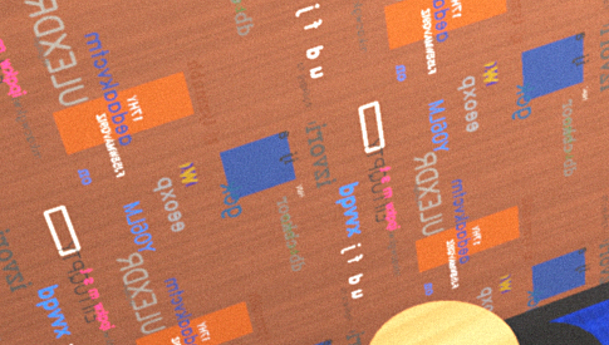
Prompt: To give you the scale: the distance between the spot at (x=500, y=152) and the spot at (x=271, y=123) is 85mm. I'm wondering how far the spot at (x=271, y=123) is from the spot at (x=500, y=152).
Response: 85mm

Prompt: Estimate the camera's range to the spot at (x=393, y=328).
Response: 277mm

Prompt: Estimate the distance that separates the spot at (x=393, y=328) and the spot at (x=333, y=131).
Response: 153mm

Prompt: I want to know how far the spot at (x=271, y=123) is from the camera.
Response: 413mm

